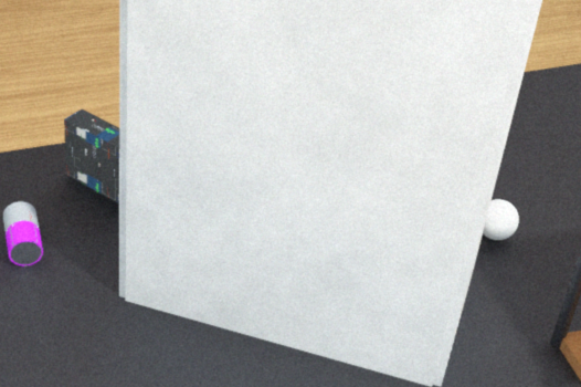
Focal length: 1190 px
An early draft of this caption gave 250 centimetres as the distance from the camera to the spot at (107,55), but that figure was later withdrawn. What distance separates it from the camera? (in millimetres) 3221
